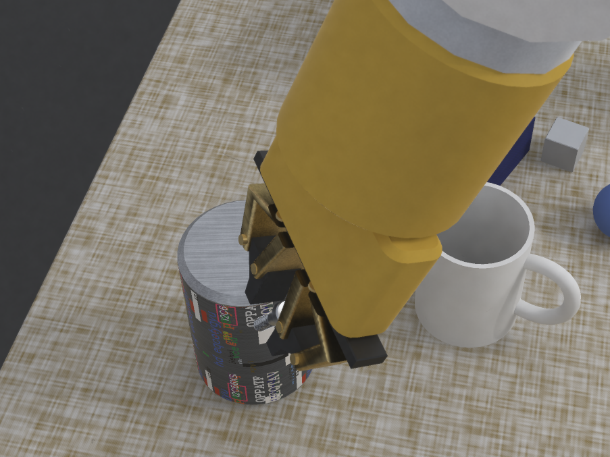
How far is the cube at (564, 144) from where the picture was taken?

767 millimetres

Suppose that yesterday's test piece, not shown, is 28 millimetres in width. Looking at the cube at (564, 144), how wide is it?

28 millimetres

